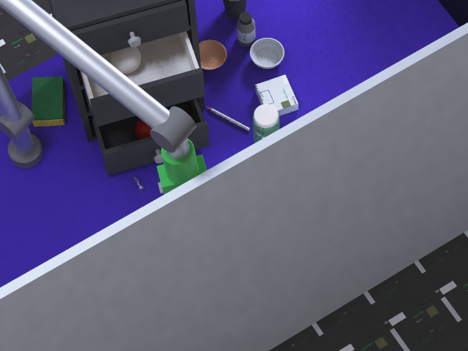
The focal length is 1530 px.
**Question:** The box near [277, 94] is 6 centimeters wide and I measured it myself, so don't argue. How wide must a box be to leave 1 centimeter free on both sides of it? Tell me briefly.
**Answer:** Going by the figure you gave, it's 8 centimeters.

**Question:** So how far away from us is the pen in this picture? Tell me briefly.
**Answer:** 264 centimeters from the camera.

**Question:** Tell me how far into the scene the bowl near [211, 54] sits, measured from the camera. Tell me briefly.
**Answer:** The camera is 270 centimeters from the bowl near [211, 54].

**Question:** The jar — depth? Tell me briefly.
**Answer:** 253 centimeters from the camera.

